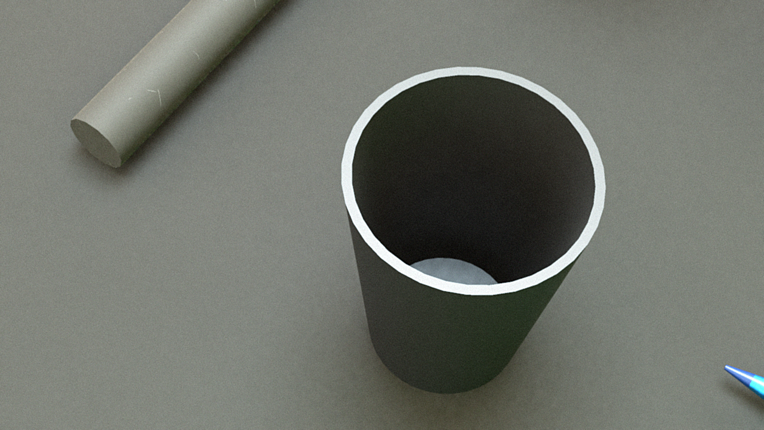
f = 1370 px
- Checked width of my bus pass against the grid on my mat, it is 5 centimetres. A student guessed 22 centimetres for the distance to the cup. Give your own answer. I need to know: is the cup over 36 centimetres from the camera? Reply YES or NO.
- YES.
